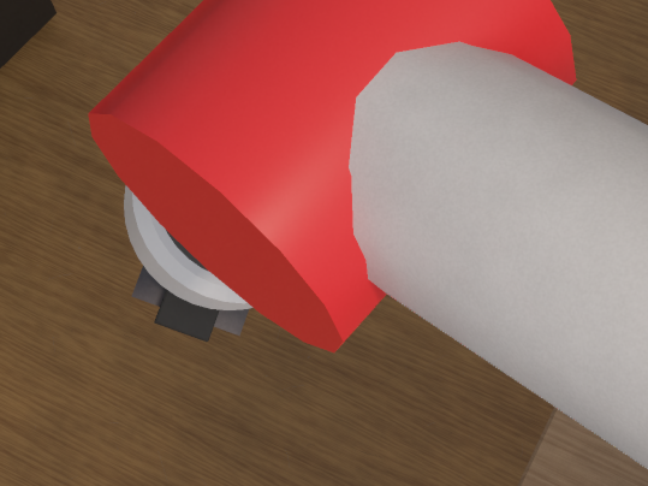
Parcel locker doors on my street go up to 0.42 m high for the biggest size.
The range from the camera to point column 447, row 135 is 0.309 m.
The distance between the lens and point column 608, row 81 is 1.753 m.
